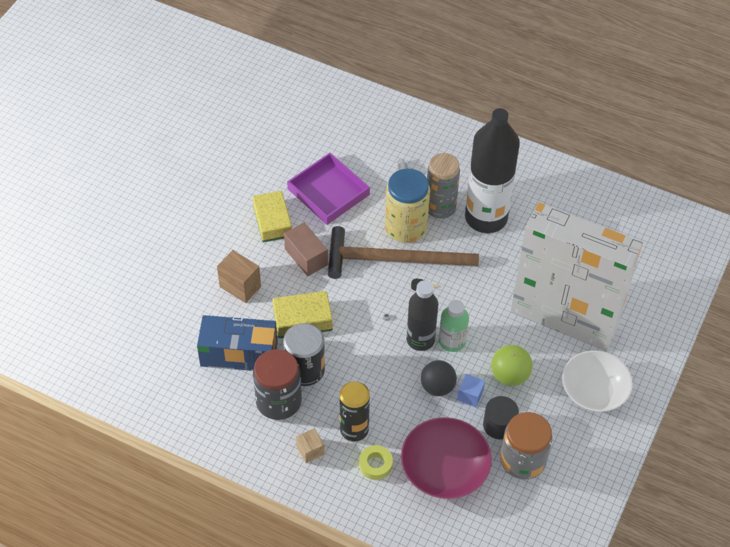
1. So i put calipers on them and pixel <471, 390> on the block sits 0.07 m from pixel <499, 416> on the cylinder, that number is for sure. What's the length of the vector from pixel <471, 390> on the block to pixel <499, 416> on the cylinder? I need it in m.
I get 0.07 m.
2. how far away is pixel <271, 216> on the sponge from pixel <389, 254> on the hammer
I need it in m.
I get 0.22 m.
